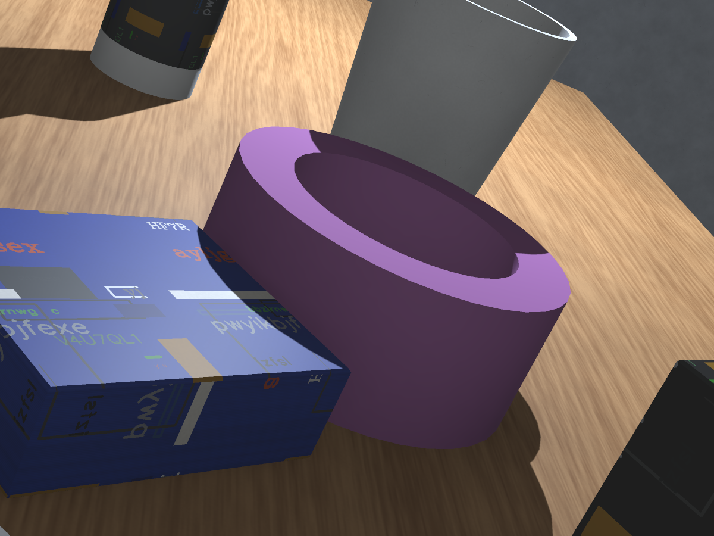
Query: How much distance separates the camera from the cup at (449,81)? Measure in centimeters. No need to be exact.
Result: 43
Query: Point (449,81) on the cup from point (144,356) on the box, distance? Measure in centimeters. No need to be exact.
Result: 20
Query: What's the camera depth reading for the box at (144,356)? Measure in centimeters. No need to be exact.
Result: 27
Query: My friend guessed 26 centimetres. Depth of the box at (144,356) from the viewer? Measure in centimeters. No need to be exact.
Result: 27
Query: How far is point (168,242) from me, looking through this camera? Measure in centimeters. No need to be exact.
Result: 33
